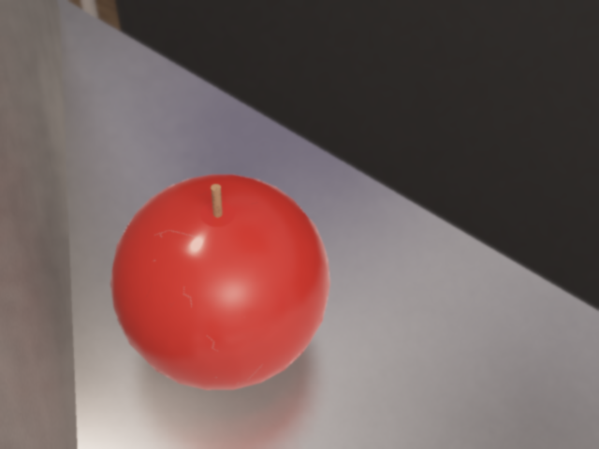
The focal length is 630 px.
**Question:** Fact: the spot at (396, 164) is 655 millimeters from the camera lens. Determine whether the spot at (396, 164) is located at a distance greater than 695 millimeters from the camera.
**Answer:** No.

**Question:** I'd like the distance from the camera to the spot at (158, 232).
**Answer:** That's 155 millimeters.

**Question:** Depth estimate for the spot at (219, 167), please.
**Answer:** 246 millimeters.

